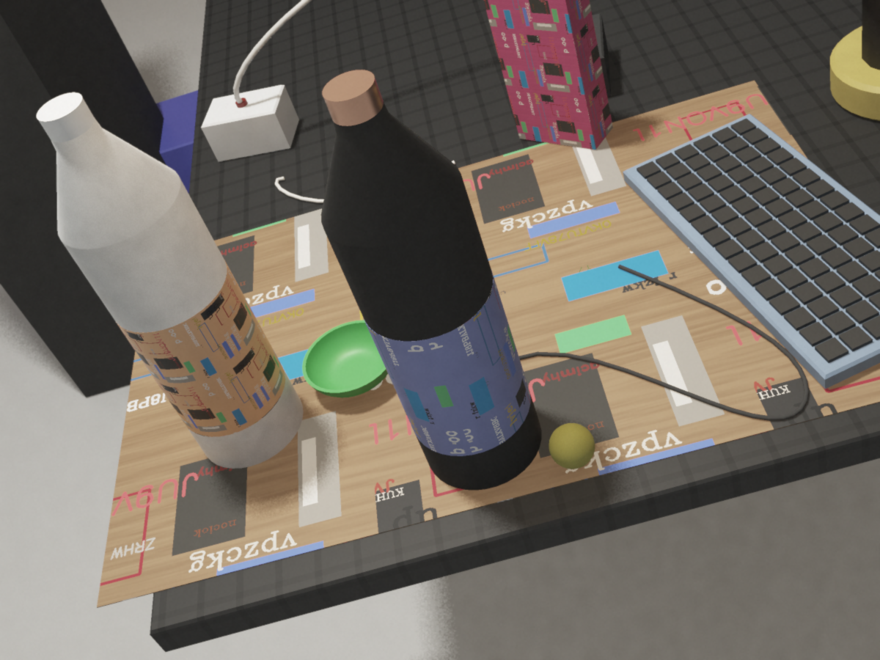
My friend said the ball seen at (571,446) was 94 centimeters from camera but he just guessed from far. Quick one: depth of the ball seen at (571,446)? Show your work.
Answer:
True size ~ 3.1 cm
Endpoints: (555, 429), (588, 462)
Size in pixels = sqrt((588 - 555)**2 + (462 - 429)**2) = 47 px
Focal length ~ 1040 px
Depth = focal length * true size / size in pixels = 1040 * 3.1 / 47 = 68.6 cm
